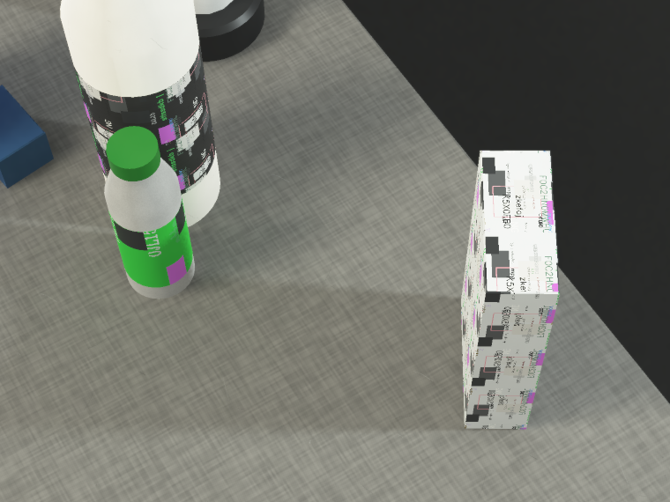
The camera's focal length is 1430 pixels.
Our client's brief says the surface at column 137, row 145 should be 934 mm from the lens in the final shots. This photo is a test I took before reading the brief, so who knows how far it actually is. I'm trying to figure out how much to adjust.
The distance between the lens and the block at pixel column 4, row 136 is 958 mm.
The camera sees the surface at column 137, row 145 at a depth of 821 mm.
